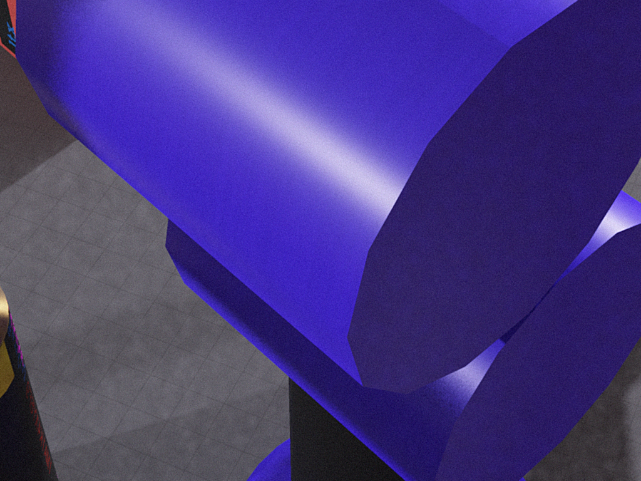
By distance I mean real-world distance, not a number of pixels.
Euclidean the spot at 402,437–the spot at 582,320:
50 mm
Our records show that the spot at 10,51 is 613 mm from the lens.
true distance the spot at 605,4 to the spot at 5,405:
236 mm
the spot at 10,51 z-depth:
613 mm
